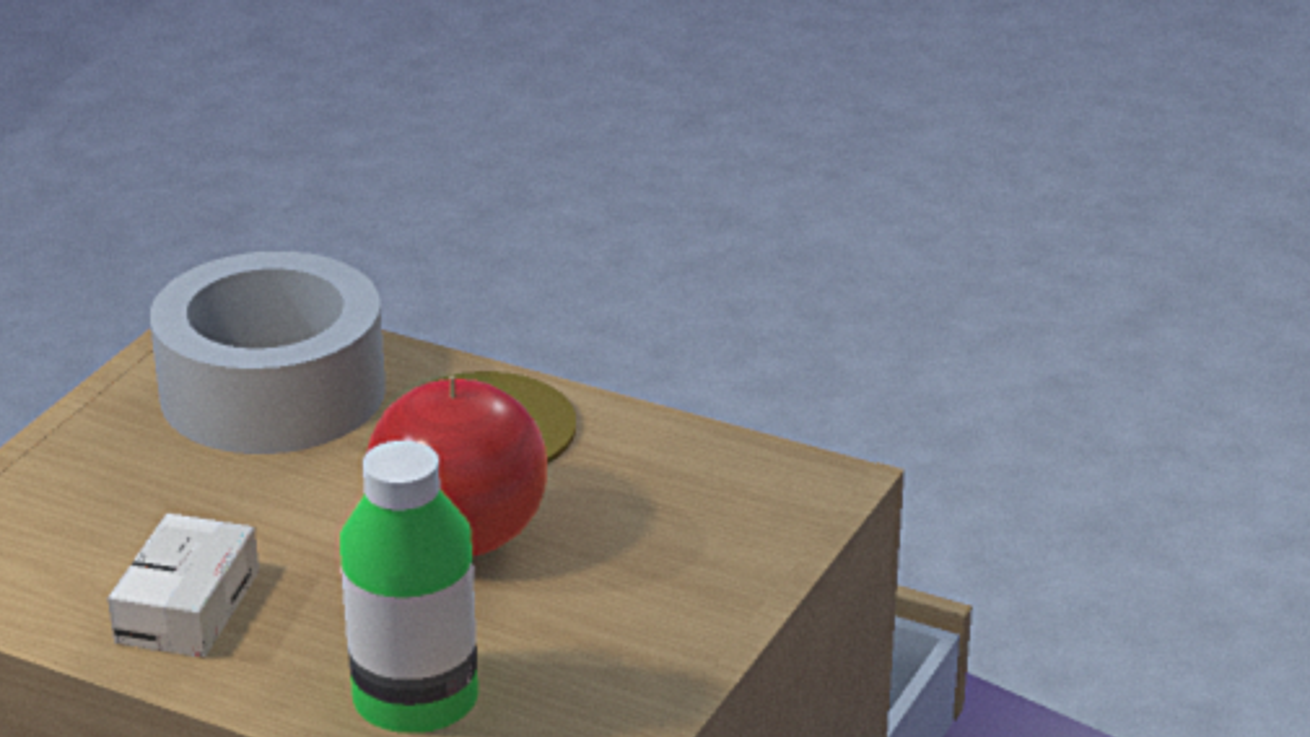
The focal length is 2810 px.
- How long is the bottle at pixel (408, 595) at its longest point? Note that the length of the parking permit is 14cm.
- 12.5cm
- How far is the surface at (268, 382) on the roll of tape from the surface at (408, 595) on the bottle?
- 22.9cm
